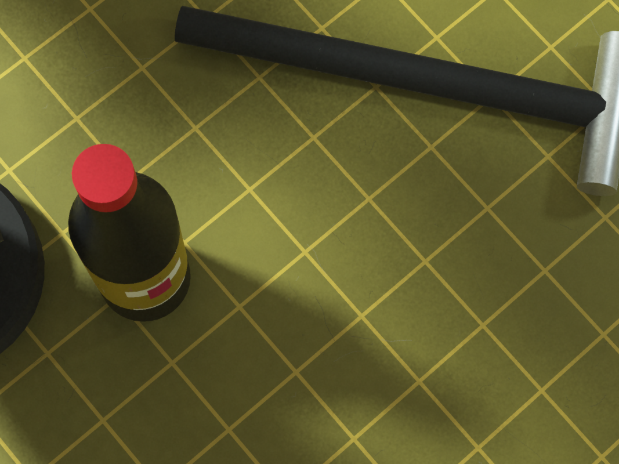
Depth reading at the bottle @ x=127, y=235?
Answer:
68.9 cm
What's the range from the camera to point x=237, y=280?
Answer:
86.1 cm
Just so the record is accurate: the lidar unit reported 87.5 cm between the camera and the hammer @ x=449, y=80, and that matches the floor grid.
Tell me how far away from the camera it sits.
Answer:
87.5 cm
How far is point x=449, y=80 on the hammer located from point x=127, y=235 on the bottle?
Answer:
28.5 cm
